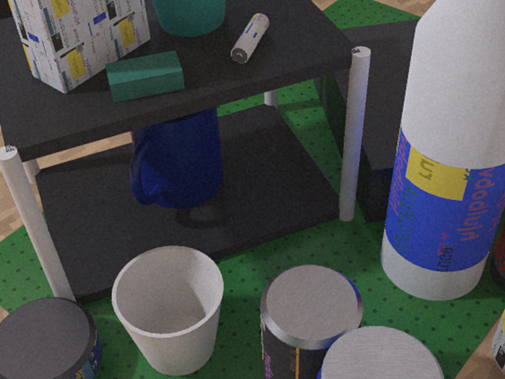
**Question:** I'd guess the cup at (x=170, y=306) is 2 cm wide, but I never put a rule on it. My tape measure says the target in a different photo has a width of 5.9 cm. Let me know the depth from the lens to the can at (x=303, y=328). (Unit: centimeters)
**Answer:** Around 41.3 cm.

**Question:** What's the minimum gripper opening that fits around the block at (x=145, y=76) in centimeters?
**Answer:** Around 3.1 cm.

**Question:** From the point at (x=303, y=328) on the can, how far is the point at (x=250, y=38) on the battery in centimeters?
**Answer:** Around 22.3 cm.

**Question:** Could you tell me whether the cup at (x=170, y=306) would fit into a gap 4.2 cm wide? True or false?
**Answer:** False.

